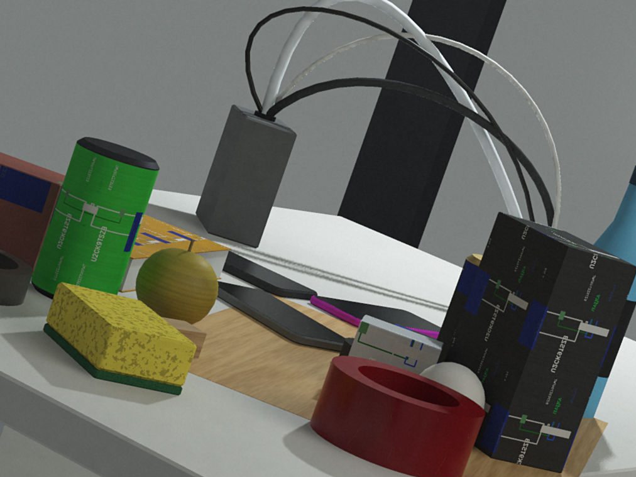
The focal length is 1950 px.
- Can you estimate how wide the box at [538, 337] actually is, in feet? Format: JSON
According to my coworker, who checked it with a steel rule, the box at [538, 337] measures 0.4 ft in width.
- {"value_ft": 0.4}
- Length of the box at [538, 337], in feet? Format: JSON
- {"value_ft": 0.6}
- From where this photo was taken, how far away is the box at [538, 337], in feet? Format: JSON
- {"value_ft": 4.7}
